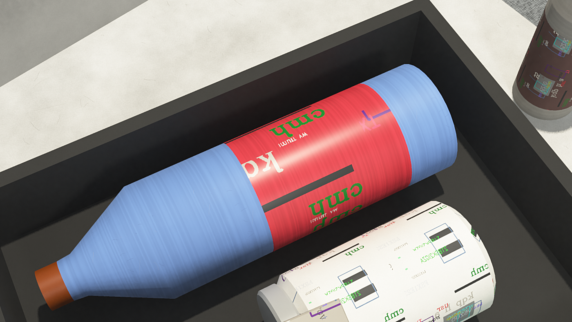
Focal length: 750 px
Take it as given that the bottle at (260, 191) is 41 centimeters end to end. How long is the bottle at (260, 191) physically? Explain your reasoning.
Actual span = 41.0 cm (given)
No estimate is needed, so the answer is 41.0 cm.
